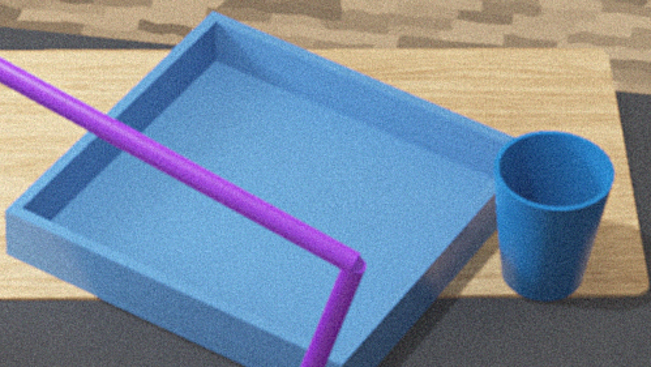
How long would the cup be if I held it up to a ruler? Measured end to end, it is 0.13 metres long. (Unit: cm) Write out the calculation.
Real size ~ 13.0 cm (as stated)
So the length is 13.0 cm.
